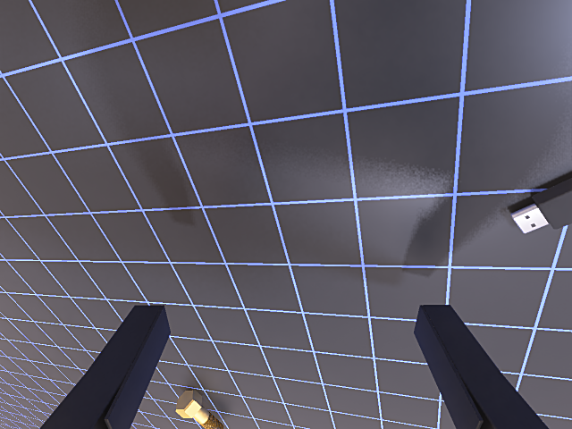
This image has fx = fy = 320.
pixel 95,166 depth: 13.4 centimeters
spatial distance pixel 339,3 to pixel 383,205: 6.1 centimeters
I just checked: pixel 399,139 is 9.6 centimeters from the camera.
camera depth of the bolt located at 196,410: 23 centimeters
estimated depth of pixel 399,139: 9.6 centimeters
